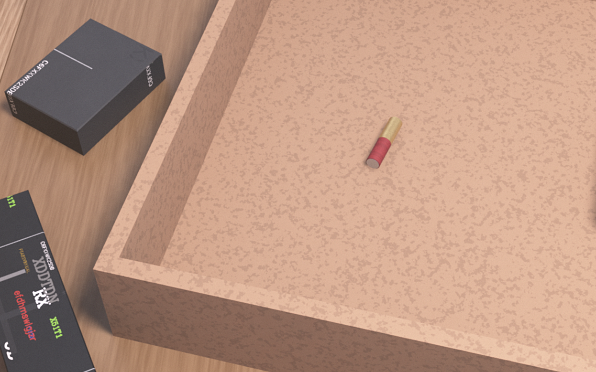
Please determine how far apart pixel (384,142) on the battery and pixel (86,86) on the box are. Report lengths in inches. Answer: Approx. 8.7 in.
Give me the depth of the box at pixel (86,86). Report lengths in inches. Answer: Approx. 29.7 in.
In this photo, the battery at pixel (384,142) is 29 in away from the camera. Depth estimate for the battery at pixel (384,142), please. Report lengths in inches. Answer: 29 in.
